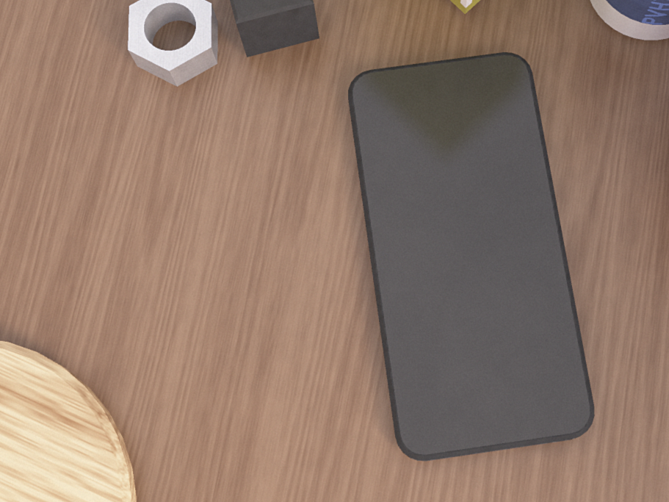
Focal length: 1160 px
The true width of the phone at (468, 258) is 0.073 meters.
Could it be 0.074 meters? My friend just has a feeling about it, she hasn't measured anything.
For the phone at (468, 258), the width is 0.073 meters.
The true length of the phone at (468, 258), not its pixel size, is 0.151 meters.
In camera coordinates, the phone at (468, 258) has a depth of 0.437 meters.
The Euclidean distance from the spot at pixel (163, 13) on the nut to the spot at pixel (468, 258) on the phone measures 0.156 meters.
